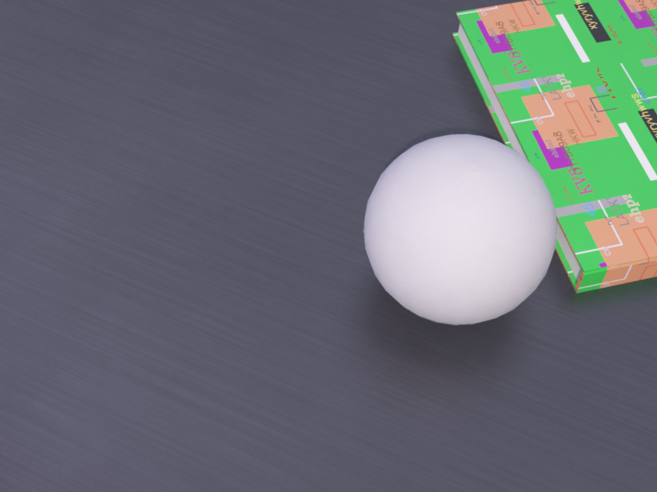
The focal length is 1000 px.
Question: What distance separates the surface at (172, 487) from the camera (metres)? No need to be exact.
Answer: 0.33

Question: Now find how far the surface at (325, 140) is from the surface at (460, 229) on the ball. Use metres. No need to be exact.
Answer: 0.12

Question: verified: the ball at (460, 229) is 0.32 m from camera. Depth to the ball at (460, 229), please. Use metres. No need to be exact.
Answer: 0.32

